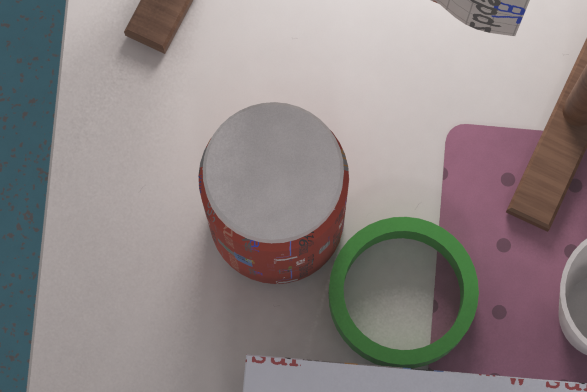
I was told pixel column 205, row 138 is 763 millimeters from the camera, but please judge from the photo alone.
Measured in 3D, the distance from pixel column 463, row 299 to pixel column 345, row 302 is 78 millimeters.
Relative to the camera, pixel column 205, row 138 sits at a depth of 1055 millimeters.
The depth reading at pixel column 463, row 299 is 1004 millimeters.
